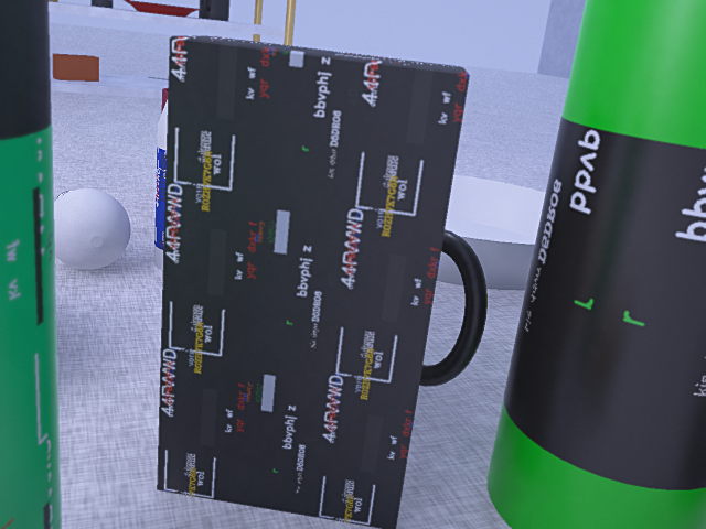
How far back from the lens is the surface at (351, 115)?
Approx. 21.6 centimeters.
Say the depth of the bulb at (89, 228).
Approx. 44.8 centimeters.
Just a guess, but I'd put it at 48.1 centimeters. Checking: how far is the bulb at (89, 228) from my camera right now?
Approx. 44.8 centimeters.
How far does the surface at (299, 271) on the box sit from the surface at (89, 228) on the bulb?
Approx. 26.3 centimeters.
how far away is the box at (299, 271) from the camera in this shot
Approx. 23.4 centimeters.
